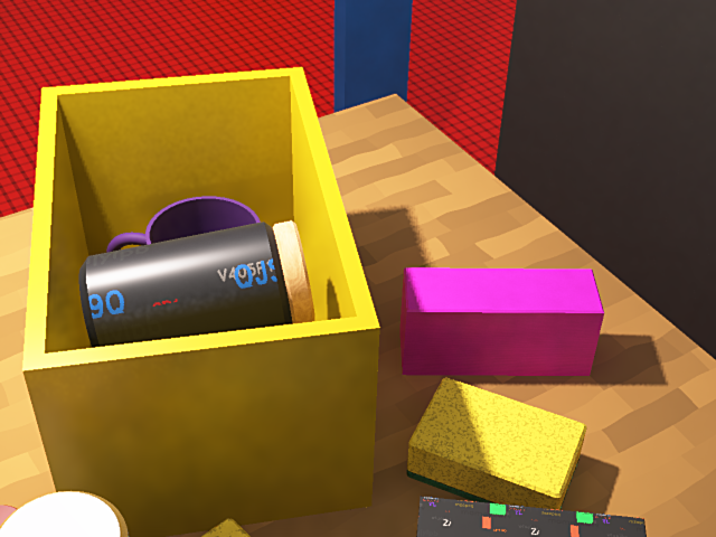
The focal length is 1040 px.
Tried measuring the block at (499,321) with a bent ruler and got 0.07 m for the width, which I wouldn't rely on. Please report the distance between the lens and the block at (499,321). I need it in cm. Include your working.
Actual size ≈ 8.2 cm
Edge pixels: (501, 375), (502, 269)
Apparent size = √((502 - 501)² + (375 - 269)²) = 106 px
Depth = focal length · actual size / apparent size = 1040 · 8.2 / 106 = 80.5 cm
